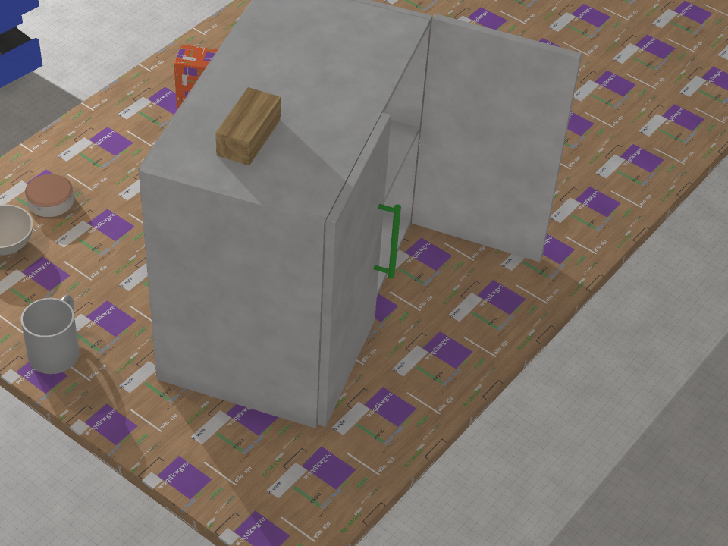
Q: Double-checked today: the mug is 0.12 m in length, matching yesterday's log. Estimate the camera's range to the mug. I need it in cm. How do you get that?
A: Real size = 12.0 cm, as given
Endpoints: (45, 298), (56, 373)
Size in pixels = sqrt((56 - 45)**2 + (373 - 298)**2) = 76 px
Focal length ~ 1480 px
Distance = focal length * real size / size in pixels = 1480 * 12.0 / 76 = 233.7 cm
